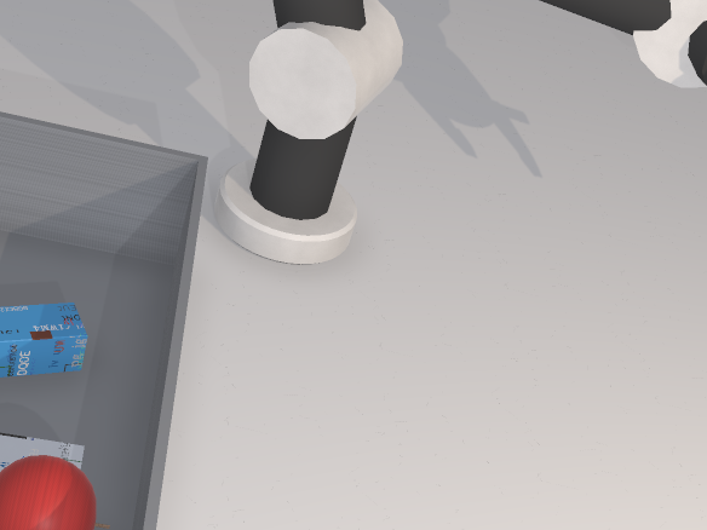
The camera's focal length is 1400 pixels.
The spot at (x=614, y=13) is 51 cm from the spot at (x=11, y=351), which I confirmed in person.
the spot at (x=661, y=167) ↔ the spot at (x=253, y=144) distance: 43.6 cm
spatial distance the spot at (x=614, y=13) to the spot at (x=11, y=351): 51 cm
